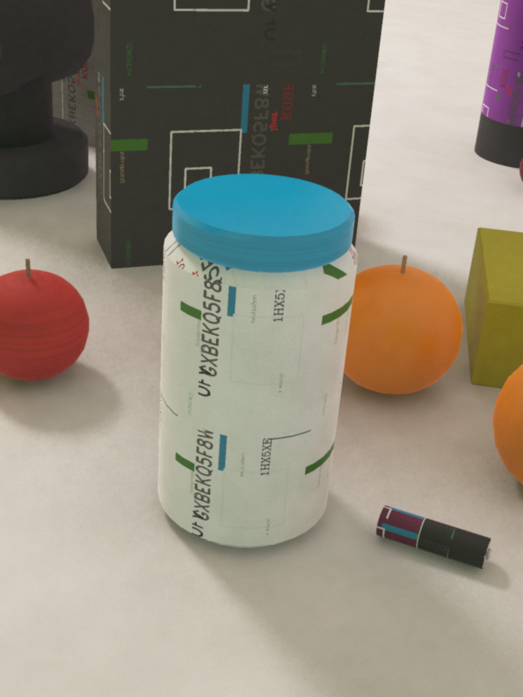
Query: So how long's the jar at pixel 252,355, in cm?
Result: 16.3cm, roughly.
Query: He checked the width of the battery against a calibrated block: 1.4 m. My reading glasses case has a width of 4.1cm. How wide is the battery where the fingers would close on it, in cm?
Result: About 1.4cm, going by the photo. Is 1.4 m a typo?
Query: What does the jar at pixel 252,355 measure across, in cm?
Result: Somewhere near 7.8cm.
